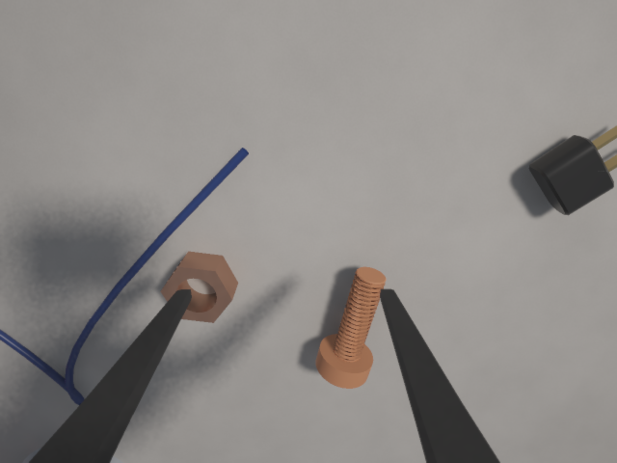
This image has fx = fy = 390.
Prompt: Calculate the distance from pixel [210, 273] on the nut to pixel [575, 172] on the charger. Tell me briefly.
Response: Close to 17.4 cm.

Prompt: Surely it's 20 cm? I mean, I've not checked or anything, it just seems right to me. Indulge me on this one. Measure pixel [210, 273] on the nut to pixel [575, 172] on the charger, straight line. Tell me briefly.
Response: ~17.4 cm

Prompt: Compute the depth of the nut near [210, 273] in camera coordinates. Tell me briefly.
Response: 19.4 cm from the camera.

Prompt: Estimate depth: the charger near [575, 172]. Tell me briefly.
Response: About 17 cm.

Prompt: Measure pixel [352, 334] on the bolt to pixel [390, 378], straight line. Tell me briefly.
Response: 6.3 cm

